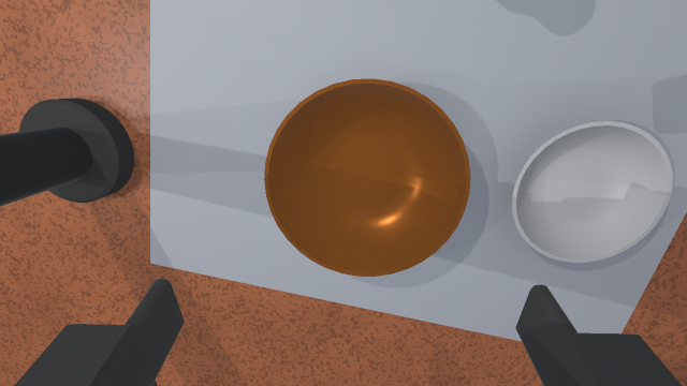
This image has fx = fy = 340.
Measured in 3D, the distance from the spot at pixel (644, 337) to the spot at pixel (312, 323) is 31.3 centimetres.
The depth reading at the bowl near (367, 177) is 28.9 centimetres.
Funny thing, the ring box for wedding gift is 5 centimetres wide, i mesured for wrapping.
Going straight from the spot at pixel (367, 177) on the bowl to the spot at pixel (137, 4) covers 22.8 centimetres.
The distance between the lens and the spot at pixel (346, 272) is 27.2 centimetres.
